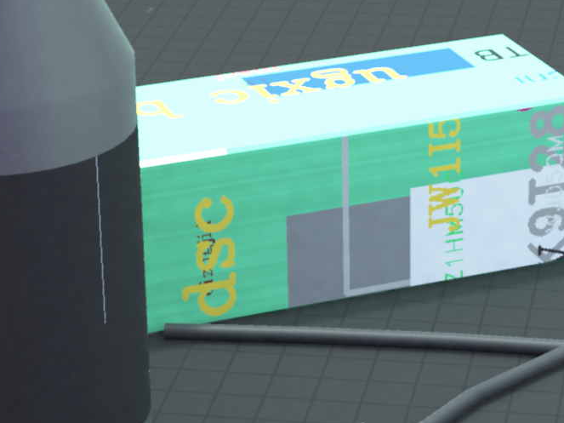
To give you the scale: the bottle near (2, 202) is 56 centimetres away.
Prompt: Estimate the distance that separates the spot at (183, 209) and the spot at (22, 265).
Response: About 12.7 centimetres

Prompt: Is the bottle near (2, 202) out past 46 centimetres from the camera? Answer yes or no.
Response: Yes

